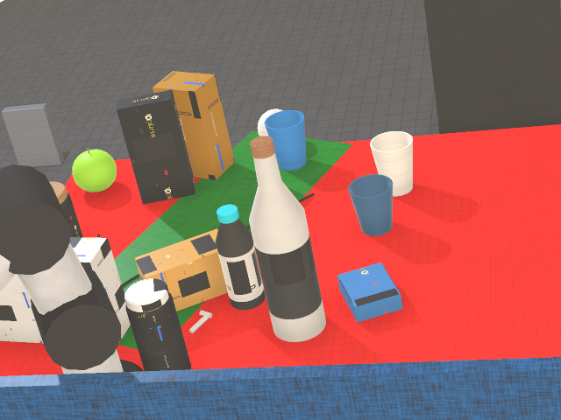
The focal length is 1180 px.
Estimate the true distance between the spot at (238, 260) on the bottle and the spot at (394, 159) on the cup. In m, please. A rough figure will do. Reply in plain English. Straight-line distance, the spot at (238, 260) on the bottle to the spot at (394, 159) on the cup: 0.3 m.
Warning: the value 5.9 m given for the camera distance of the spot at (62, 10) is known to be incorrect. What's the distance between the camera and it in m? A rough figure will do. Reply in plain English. The spot at (62, 10) is at a depth of 5.4 m.
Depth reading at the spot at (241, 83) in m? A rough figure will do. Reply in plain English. The spot at (241, 83) has a depth from the camera of 4.4 m.
